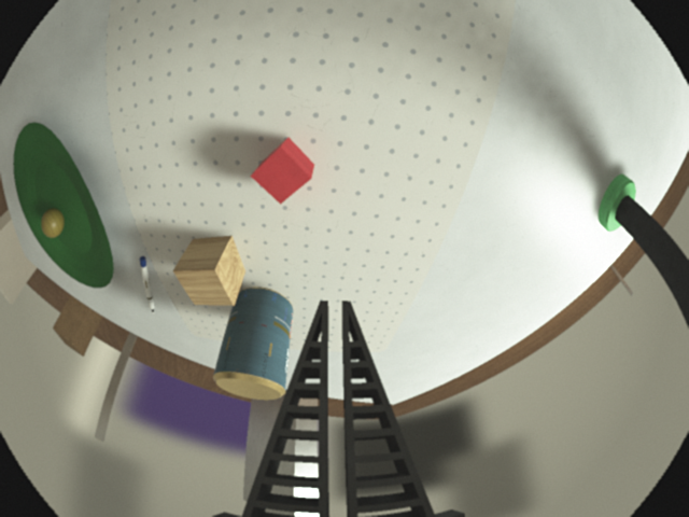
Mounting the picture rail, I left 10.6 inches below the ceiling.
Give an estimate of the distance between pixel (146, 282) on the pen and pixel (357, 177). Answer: 11.6 inches.
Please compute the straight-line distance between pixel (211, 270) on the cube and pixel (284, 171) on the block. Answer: 4 inches.
